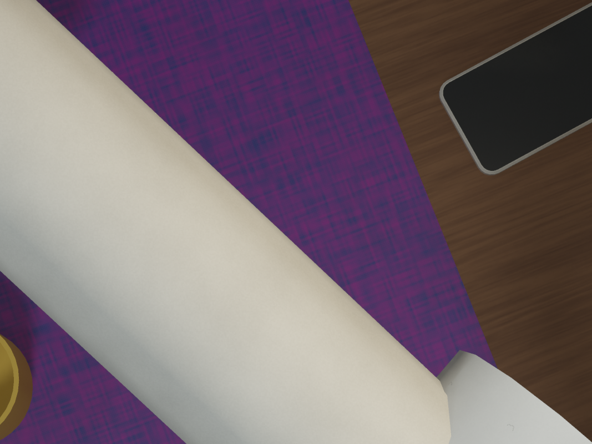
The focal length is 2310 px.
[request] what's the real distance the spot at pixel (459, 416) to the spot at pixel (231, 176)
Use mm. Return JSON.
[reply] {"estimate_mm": 682}
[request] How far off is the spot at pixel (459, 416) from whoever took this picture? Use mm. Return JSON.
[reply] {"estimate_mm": 818}
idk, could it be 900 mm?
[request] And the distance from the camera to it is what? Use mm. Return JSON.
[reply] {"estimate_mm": 818}
